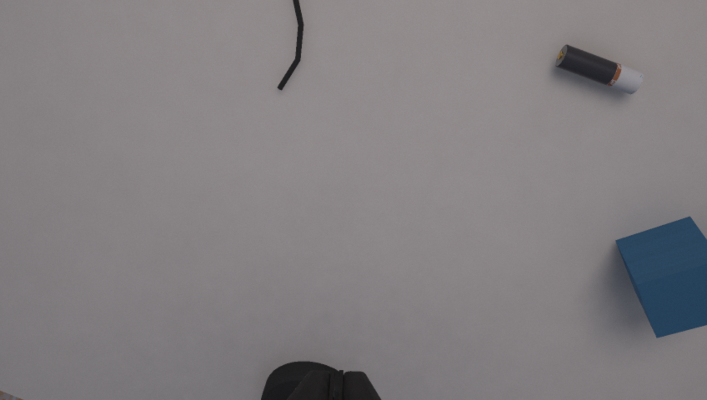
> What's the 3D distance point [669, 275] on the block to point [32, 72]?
I get 455 millimetres.
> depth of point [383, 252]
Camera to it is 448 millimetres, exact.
It's 448 millimetres away.
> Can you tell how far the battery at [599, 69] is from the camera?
342 millimetres from the camera.
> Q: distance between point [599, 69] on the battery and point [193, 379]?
I get 447 millimetres.
